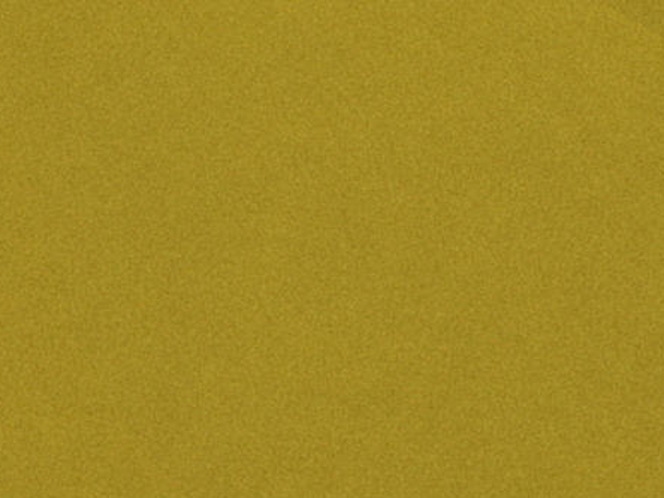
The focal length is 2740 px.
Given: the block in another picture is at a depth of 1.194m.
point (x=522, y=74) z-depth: 0.427m
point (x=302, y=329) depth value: 0.369m
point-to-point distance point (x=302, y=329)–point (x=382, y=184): 0.035m
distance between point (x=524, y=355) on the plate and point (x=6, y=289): 0.076m
